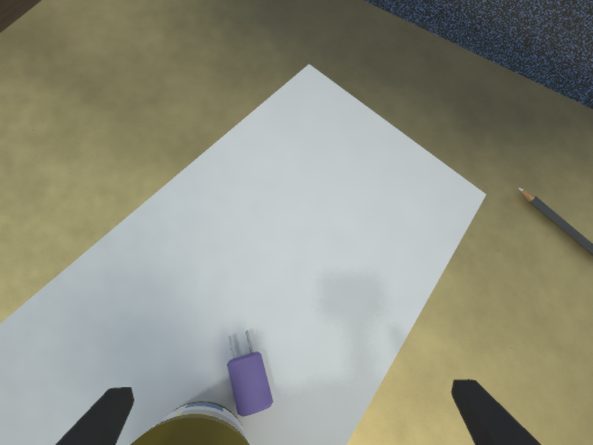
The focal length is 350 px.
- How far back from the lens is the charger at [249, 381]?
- 9.1 inches
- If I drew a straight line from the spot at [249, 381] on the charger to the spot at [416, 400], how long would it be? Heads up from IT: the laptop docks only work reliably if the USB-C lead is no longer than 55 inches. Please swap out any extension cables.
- 5.4 inches
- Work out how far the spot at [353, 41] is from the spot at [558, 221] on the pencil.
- 12.2 inches
